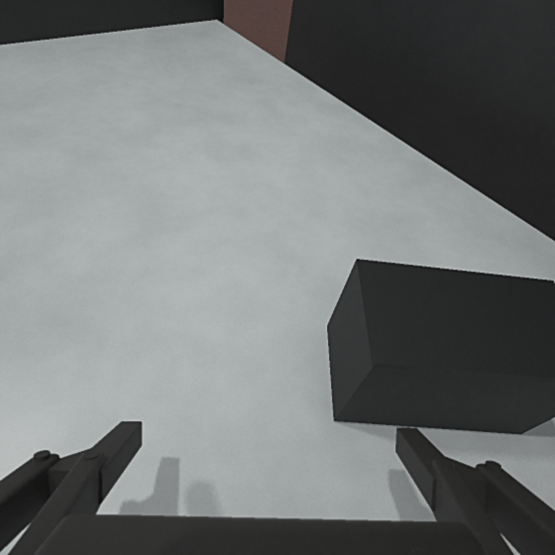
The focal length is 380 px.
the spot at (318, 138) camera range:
397 mm
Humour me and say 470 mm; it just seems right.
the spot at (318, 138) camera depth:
397 mm
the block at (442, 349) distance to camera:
169 mm
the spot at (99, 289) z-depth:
244 mm
